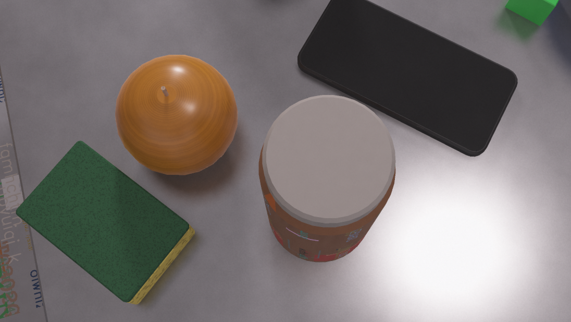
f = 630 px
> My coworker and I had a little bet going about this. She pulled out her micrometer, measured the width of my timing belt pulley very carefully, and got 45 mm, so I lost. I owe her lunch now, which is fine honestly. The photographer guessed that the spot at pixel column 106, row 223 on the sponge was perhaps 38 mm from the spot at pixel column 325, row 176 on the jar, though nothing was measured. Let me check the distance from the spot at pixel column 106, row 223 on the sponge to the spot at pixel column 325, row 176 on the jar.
About 171 mm.
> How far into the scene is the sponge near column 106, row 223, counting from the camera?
Somewhere near 399 mm.
